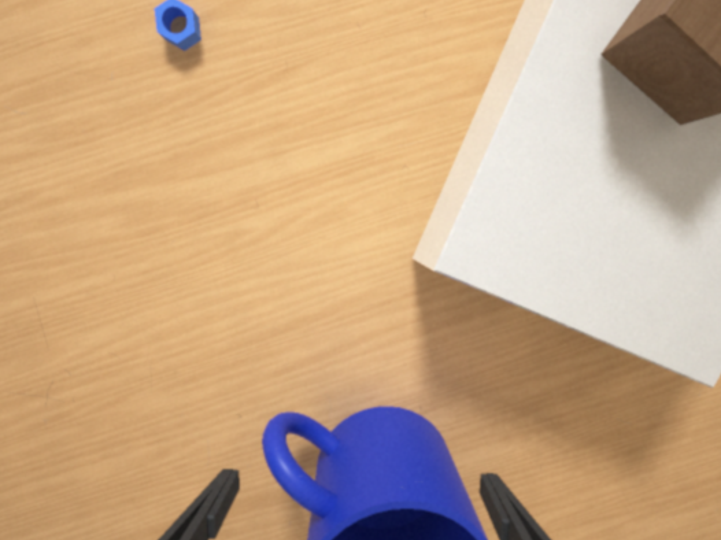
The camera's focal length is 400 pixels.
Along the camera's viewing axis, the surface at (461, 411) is 21.8cm out.
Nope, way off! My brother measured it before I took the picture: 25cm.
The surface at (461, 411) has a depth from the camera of 25cm.
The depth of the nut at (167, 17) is 21.6cm.
